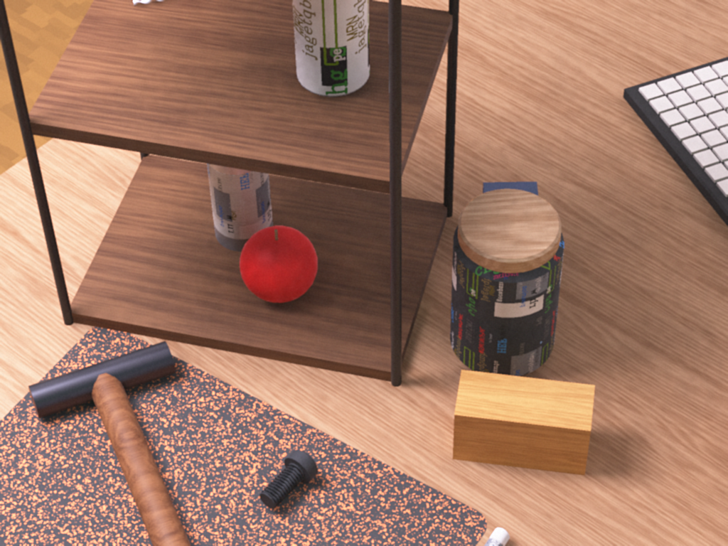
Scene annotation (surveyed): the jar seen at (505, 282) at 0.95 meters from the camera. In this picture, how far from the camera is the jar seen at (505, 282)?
0.95 meters

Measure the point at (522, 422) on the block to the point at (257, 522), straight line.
0.16 meters

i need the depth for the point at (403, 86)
0.94 meters

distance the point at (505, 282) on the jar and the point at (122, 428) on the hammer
0.24 meters

